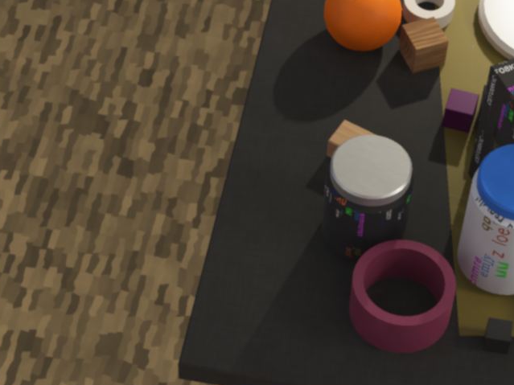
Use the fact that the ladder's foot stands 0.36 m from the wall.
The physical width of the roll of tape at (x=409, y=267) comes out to 0.09 m.
